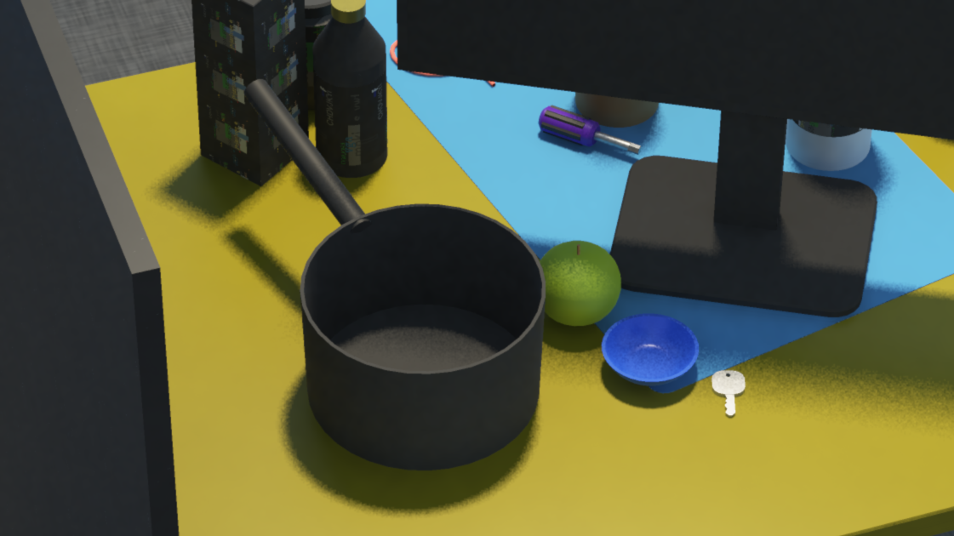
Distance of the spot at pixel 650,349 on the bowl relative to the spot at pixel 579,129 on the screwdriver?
approx 27 cm
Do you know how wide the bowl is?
About 8 cm across.
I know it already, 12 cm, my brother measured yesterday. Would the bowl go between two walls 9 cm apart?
no
